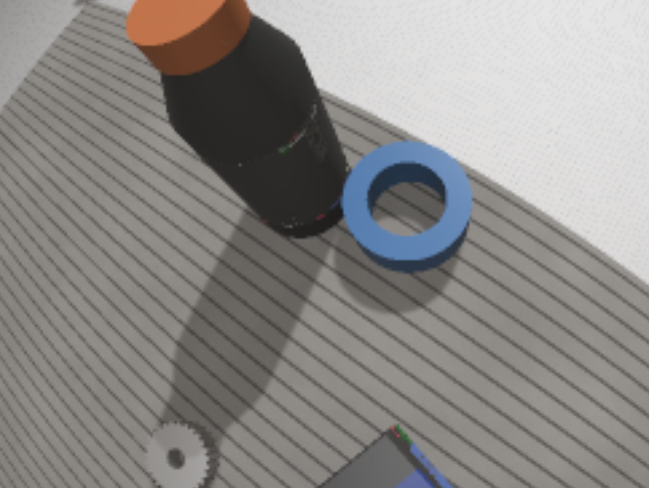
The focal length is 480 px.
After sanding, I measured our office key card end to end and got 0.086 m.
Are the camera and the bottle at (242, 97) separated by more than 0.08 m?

yes

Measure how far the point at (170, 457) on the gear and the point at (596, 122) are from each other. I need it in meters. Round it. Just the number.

0.97

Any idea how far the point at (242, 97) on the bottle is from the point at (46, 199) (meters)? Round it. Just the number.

0.2

